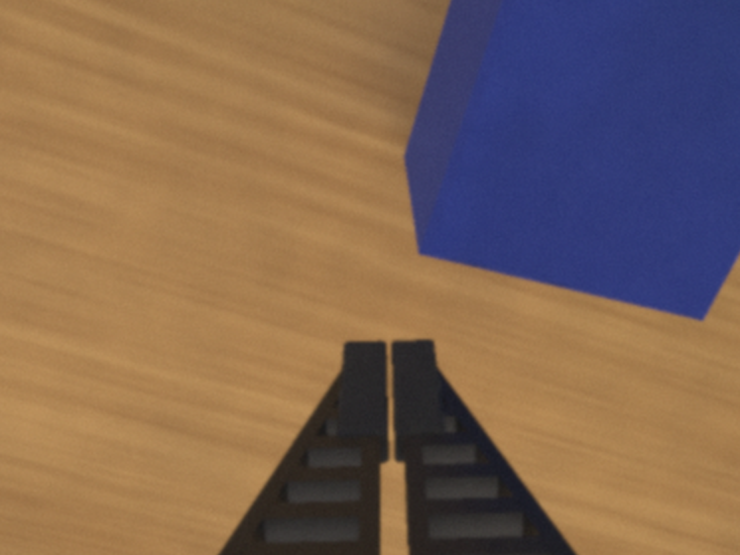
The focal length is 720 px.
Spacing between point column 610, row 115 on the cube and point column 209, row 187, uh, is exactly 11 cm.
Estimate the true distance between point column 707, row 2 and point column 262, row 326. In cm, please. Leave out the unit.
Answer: 14.5
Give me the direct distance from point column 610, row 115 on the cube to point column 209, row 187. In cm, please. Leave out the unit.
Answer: 11
